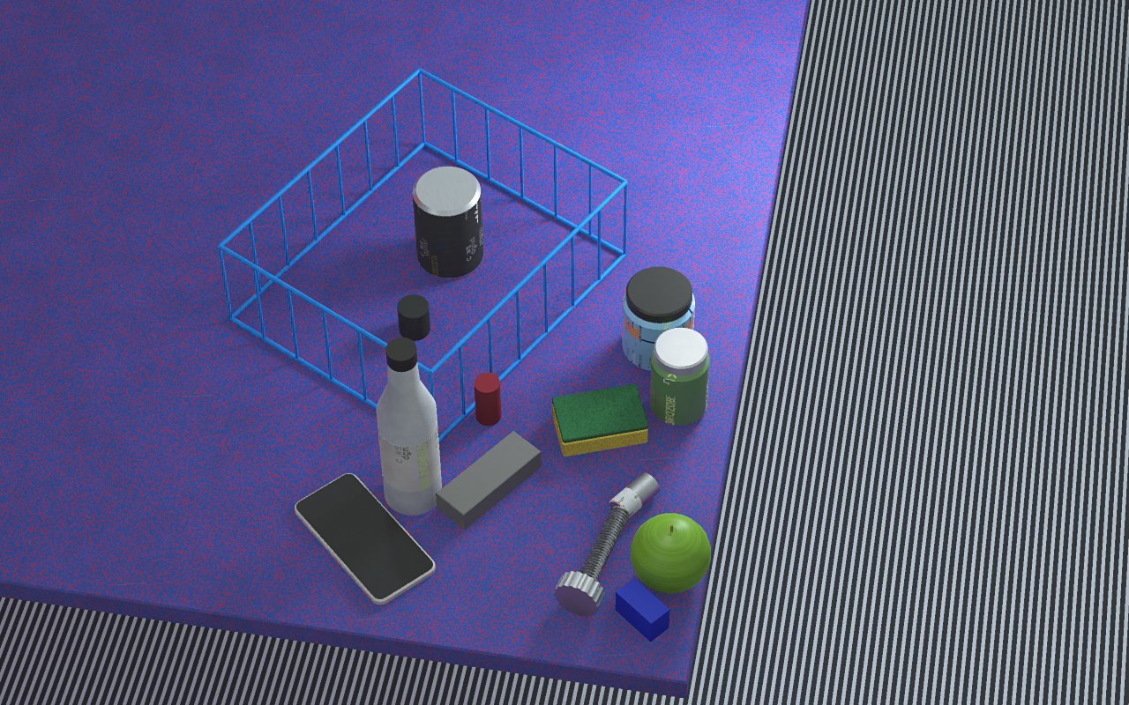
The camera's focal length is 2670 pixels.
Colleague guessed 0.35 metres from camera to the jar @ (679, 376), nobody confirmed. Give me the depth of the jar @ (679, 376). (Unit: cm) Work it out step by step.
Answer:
Actual span ≈ 5.9 cm
Edge pixels: (651, 375), (709, 377)
Span in pixels = √((709 − 651)² + (377 − 375)²) = 58 px
Depth = focal length × actual span / span in pixels = 2670 × 5.9 / 58 = 271.6 cm
